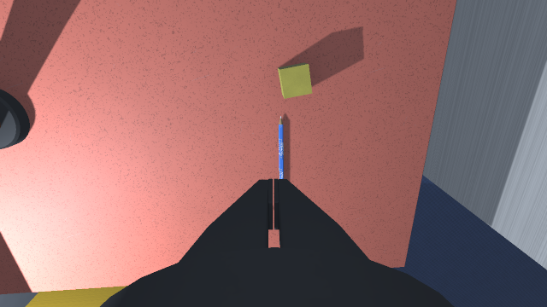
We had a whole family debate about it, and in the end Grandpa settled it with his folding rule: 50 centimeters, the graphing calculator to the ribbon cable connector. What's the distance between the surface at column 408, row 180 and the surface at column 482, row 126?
Roughly 37.8 centimeters in a straight line.

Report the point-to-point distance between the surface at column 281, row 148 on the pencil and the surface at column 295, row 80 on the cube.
Roughly 11.4 centimeters.

